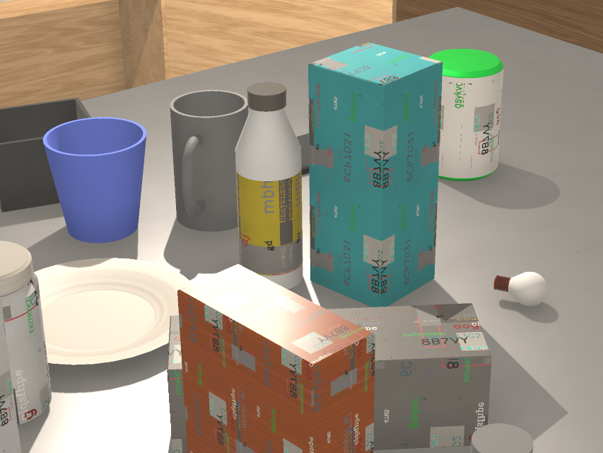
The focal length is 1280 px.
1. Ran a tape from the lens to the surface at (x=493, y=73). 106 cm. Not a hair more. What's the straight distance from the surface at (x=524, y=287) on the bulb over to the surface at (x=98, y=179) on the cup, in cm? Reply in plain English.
The distance from the surface at (x=524, y=287) on the bulb to the surface at (x=98, y=179) on the cup is 32.7 cm.
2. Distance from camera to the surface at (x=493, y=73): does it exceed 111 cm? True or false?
False.
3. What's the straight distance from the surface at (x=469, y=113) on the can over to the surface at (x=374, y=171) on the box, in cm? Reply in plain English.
A string stretched from the surface at (x=469, y=113) on the can to the surface at (x=374, y=171) on the box would measure 23.4 cm.
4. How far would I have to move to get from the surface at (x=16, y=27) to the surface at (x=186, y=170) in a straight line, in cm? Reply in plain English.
Measured in 3D, the distance from the surface at (x=16, y=27) to the surface at (x=186, y=170) is 97.4 cm.
